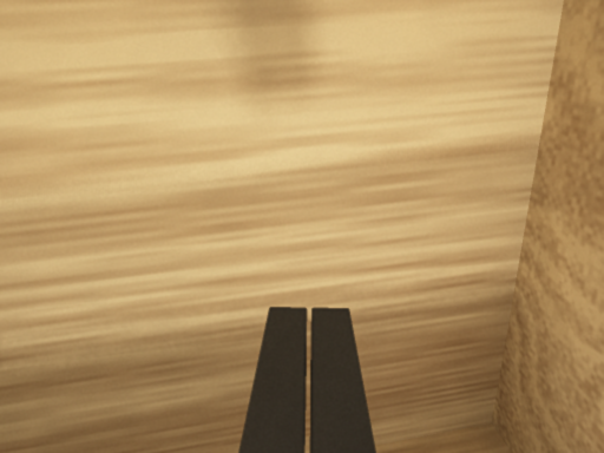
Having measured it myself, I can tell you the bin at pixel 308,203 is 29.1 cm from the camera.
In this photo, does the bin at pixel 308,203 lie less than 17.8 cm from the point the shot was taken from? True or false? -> false
